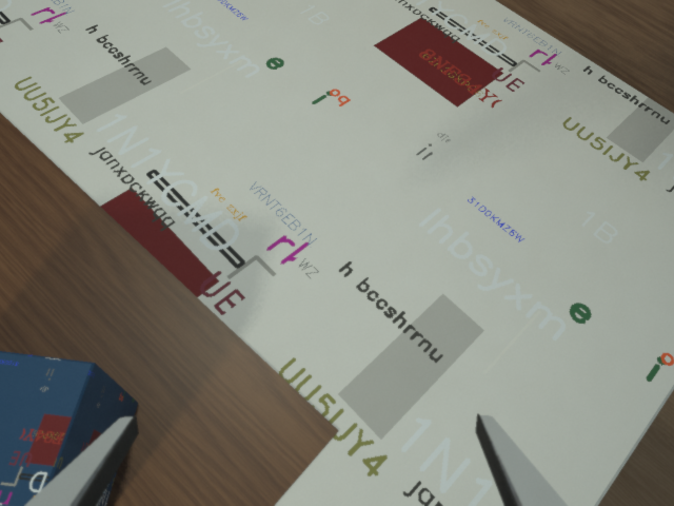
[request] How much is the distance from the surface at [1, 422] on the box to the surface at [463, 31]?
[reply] 41.5 centimeters.
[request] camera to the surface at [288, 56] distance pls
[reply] 39.6 centimeters.
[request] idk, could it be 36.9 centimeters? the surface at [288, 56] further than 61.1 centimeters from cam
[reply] No.
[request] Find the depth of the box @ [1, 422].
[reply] 18.9 centimeters.
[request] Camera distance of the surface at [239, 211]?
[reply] 32.1 centimeters.
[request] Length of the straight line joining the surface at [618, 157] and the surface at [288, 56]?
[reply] 26 centimeters.
